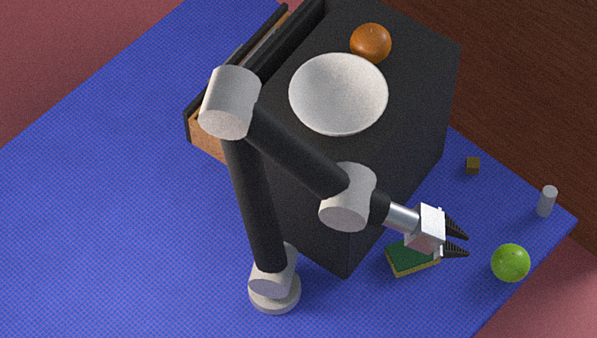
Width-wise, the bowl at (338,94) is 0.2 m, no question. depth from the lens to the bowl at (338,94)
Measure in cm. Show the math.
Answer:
Physical span = 20.0 cm (your figure)
Opposite edges: (306, 125), (369, 62)
Apparent span = √((369 - 306)² + (125 - 62)²) = 89 px
Focal length ≈ 1210 px
Distance from the camera = focal length × physical span / apparent span = 1210 × 20.0 / 89 = 271.9 cm
